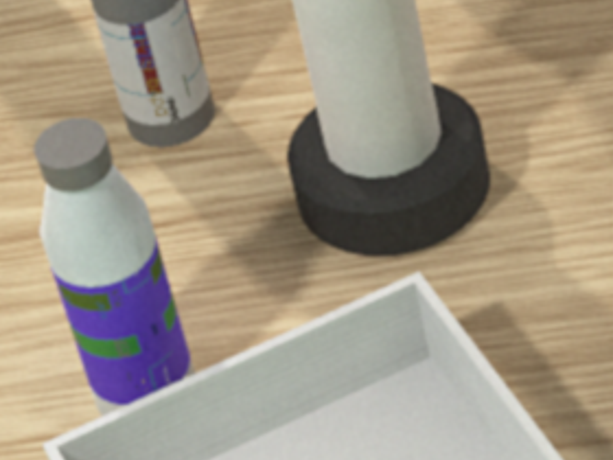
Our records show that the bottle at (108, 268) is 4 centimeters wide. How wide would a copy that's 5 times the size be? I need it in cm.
20 cm.

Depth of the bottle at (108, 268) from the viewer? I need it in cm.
105.2 cm.

